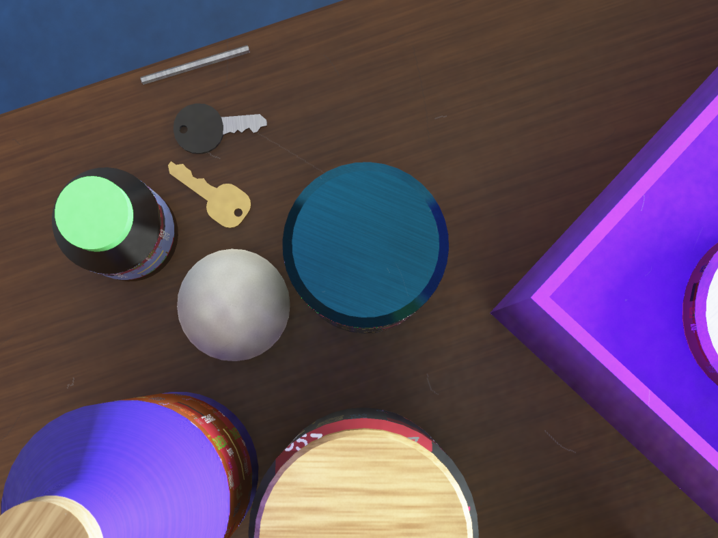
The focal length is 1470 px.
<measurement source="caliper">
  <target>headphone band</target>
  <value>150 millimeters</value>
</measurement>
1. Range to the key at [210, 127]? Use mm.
700
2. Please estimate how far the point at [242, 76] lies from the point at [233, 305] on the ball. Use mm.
123
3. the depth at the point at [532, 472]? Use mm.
693
